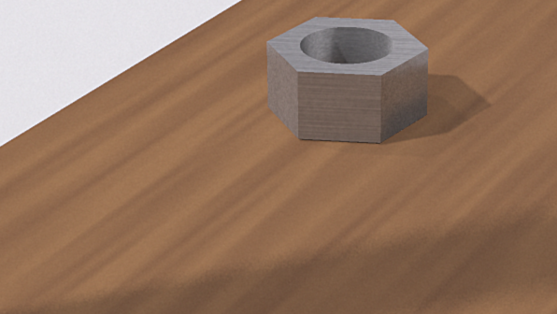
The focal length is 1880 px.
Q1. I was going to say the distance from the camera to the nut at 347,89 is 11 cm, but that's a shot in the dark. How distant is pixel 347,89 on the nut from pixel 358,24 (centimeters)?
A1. 1.7

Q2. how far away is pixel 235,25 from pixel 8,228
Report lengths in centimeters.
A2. 7

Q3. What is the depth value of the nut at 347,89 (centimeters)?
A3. 24.9

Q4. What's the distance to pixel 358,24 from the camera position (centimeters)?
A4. 26.3

